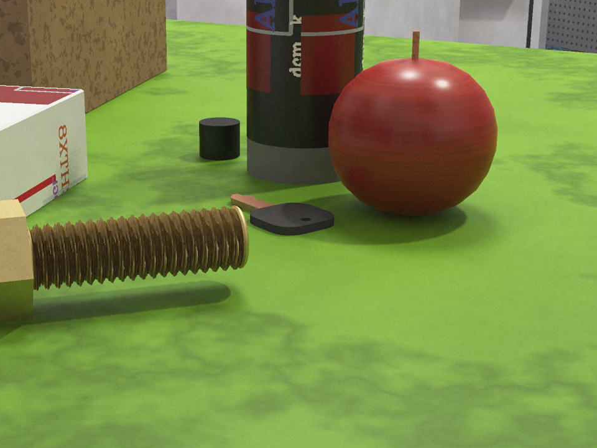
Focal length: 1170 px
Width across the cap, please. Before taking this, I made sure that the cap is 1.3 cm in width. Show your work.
Physical span = 1.3 cm (as stated)
So the width is 1.3 cm.
